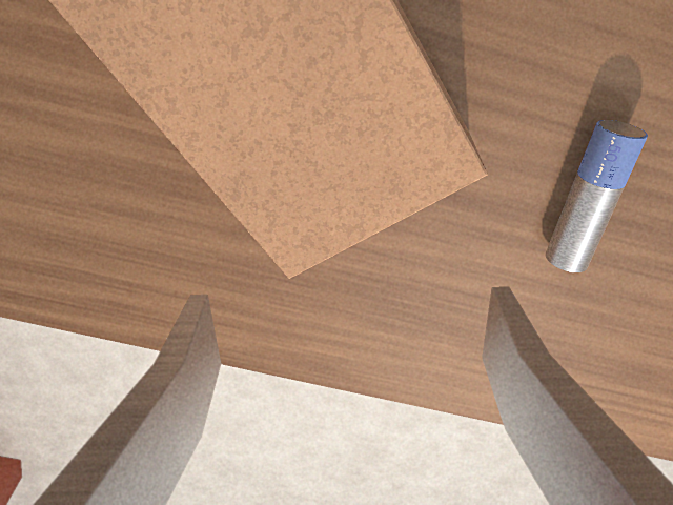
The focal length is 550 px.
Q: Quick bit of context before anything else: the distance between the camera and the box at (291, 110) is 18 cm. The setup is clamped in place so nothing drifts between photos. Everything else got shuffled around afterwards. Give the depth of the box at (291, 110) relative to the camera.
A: 18 cm
